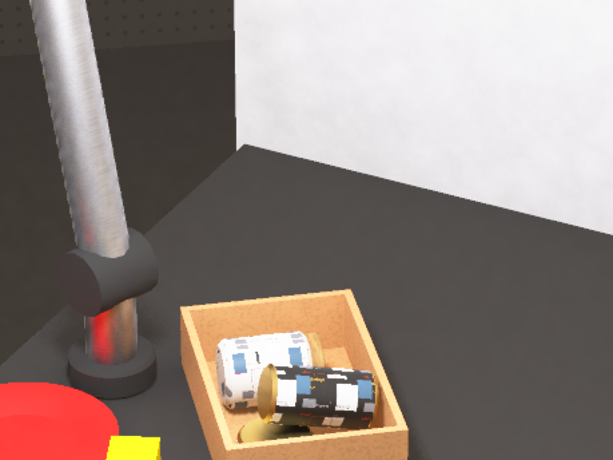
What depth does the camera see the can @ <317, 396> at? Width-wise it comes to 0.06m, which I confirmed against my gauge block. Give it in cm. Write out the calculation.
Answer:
True size ≈ 6.0 cm (from the question)
Edge pixels: (315, 425), (319, 366)
Size in the image = √((319 - 315)² + (425 - 366)²) = 59 px
Focal length ≈ 3330 px
Depth = focal length · true size / size in the image = 3330 · 6.0 / 59 = 338.6 cm
